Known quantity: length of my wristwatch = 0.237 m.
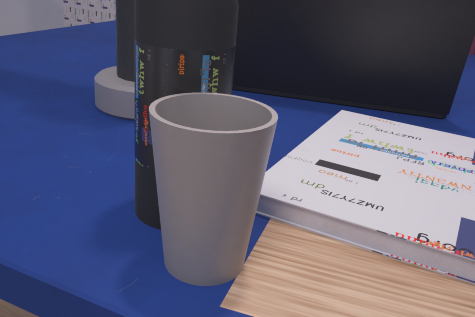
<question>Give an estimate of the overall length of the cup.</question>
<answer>0.104 m, roughly.</answer>
